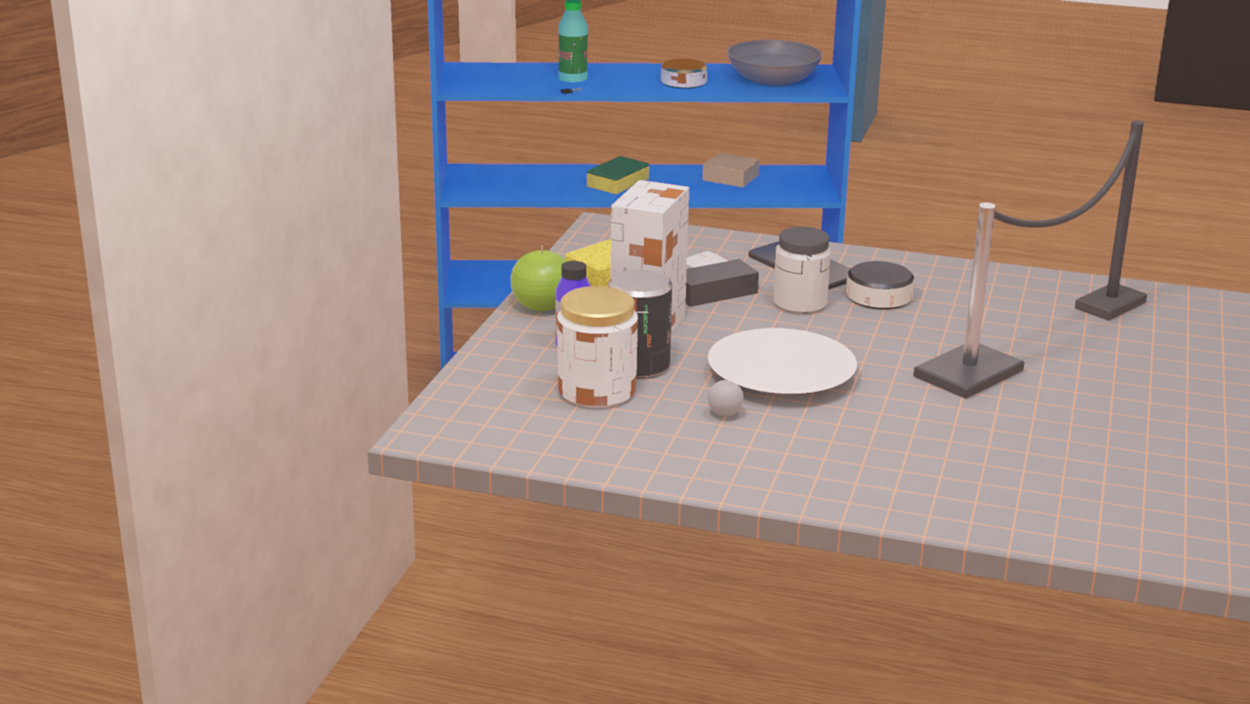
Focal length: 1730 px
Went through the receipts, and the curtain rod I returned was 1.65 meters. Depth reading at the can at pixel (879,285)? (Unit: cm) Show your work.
Physical span ≈ 8.3 cm
Opposite edges: (846, 285), (912, 285)
Span in the image = 912 − 846 = 66 px
Distance from the camera = focal length × physical span ÷ span in the image = 1730 × 8.3 ÷ 66 = 217.6 cm
